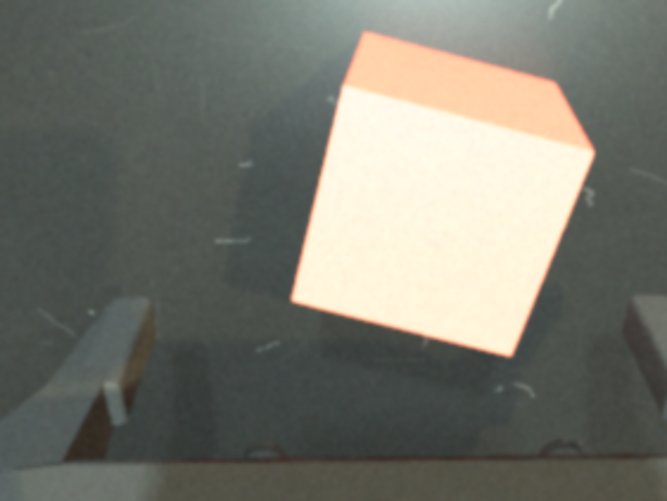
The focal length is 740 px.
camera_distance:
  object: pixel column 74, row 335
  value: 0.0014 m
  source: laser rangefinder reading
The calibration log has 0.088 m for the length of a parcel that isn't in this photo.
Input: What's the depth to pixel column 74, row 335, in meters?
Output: Roughly 0.184 m. The 0.0014 m figure must have the wrong number or unit.
